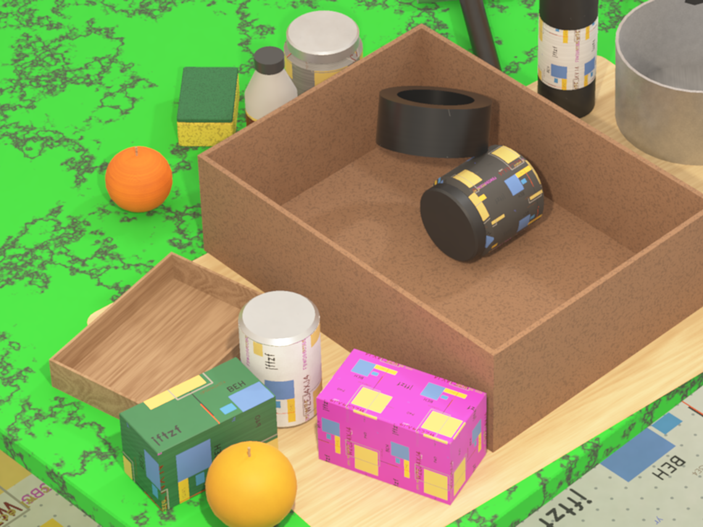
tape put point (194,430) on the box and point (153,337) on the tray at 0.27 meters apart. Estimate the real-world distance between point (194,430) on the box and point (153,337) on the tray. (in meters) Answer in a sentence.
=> Between point (194,430) on the box and point (153,337) on the tray, the distance is 0.27 m.
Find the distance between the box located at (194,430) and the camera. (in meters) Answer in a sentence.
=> The distance from the camera to the box located at (194,430) is 3.41 m.
